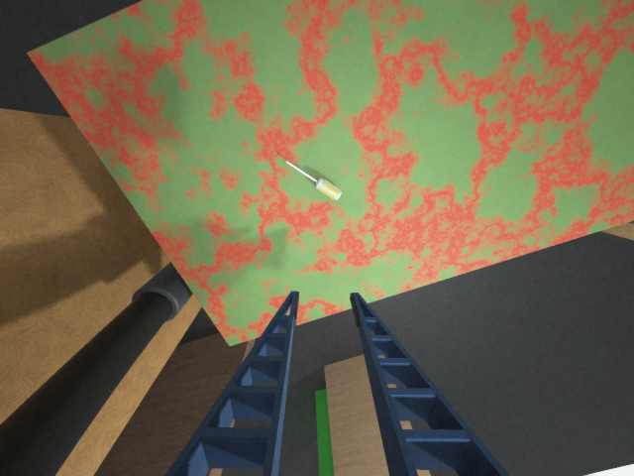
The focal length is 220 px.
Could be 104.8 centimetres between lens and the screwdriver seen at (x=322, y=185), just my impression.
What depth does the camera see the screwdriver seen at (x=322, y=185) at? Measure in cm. Around 37.2 cm
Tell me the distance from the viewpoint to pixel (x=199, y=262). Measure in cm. Around 43.5 cm
